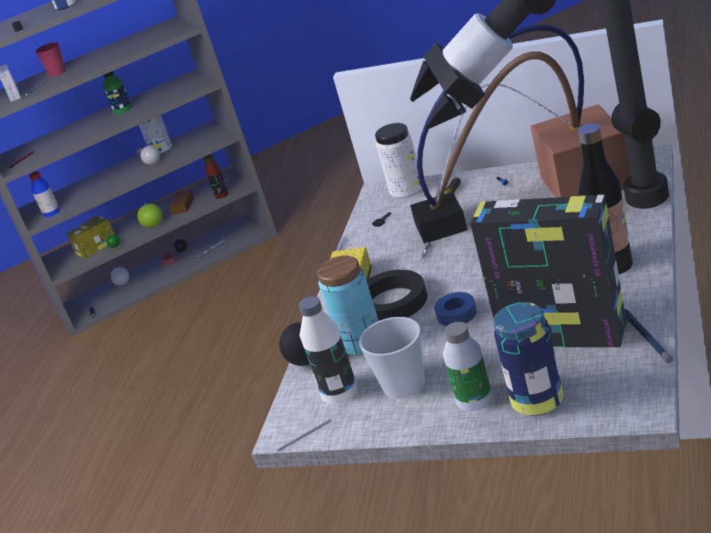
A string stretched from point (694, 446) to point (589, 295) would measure 0.98 metres.
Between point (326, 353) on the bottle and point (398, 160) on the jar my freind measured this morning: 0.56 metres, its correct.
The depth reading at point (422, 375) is 1.57 metres.
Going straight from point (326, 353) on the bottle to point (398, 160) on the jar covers 0.56 metres.
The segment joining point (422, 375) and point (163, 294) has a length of 2 metres.
